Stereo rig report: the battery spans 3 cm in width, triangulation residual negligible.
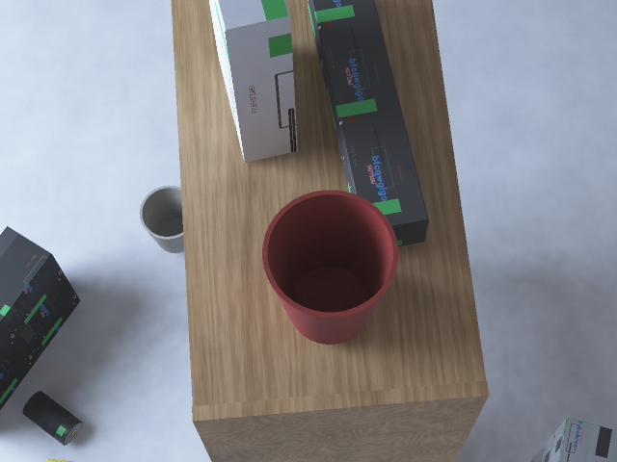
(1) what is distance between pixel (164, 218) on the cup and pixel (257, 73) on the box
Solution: Straight line: 77 cm.
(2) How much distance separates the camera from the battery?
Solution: The depth is 136 cm.
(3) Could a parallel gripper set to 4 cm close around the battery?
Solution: yes
